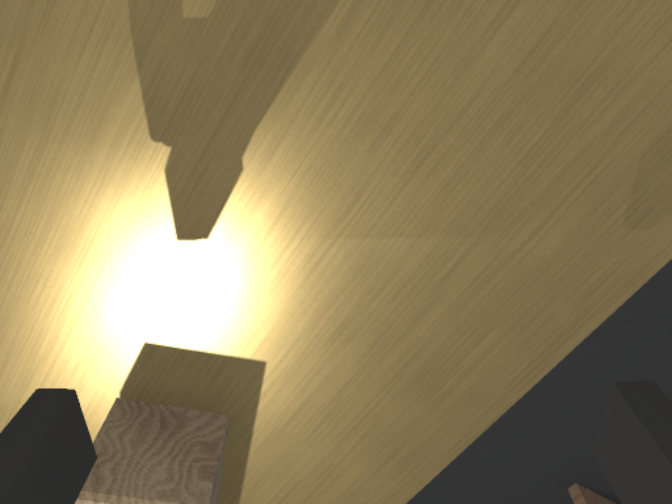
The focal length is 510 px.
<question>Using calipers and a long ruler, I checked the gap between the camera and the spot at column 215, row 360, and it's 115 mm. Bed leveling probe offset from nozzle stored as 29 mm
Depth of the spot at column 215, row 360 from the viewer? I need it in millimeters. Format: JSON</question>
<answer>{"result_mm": 115}</answer>
